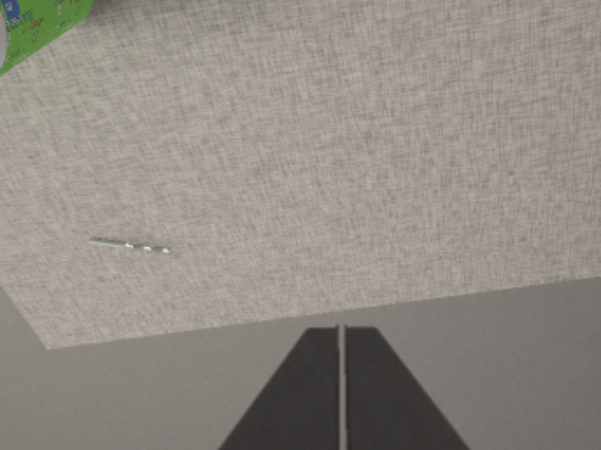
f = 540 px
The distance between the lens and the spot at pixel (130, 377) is 1787 millimetres.
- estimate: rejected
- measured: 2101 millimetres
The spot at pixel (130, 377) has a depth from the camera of 2101 millimetres.
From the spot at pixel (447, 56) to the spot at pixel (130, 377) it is 1987 millimetres.
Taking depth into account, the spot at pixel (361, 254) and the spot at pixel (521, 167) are 165 millimetres apart.
